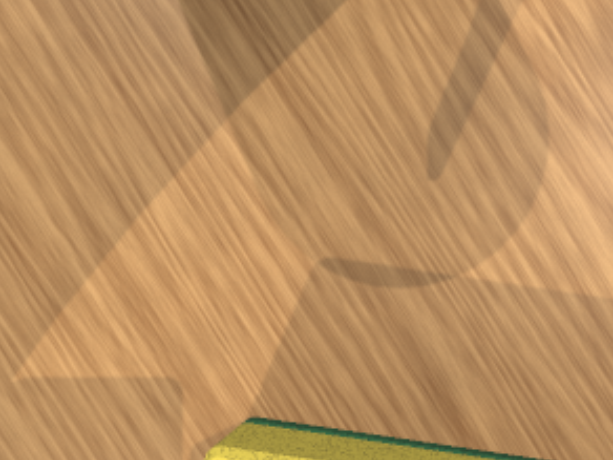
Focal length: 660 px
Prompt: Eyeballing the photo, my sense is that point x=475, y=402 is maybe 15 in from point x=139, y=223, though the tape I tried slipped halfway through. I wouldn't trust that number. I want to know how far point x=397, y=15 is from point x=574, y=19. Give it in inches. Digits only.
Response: 1.9

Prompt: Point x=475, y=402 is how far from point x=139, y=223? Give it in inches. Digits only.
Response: 4.1

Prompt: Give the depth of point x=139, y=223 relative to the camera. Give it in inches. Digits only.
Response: 7.6

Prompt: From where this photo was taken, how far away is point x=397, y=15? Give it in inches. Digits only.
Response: 7.2

